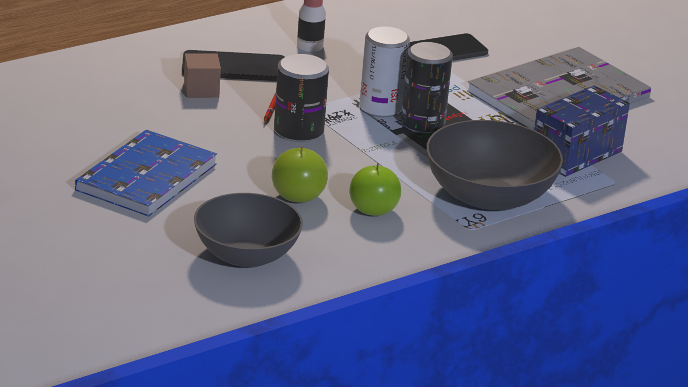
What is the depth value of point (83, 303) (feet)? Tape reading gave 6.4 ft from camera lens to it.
6.4
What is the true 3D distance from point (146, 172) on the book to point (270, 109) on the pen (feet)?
0.7
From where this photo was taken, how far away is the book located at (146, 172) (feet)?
7
